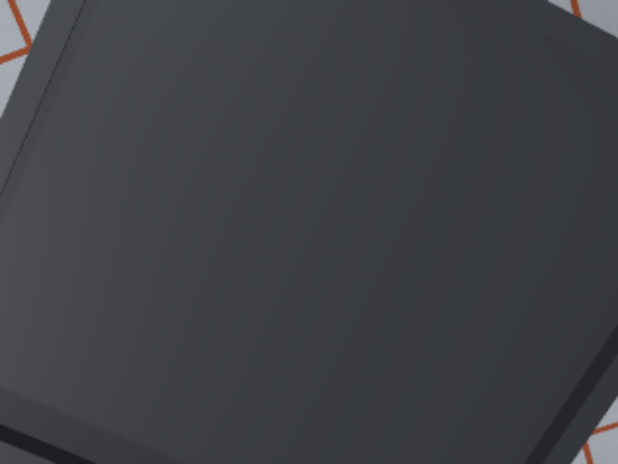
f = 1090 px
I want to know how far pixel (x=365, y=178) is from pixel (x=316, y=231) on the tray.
1.6 cm
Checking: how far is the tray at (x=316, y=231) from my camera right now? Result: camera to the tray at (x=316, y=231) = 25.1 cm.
25.1 cm
